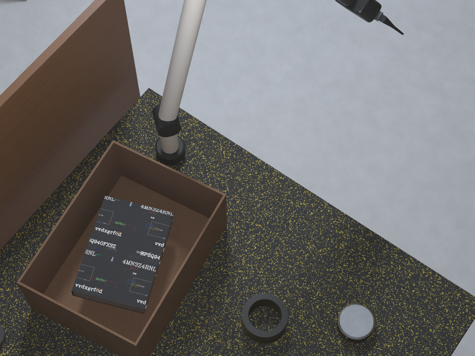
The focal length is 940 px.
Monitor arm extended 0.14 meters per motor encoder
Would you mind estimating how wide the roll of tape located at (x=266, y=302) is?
Somewhere near 0.1 meters.

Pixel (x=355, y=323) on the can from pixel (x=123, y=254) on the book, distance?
My estimate is 0.55 meters.

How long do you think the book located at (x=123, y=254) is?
0.25 meters end to end.

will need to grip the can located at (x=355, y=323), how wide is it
I'd estimate 0.08 meters.

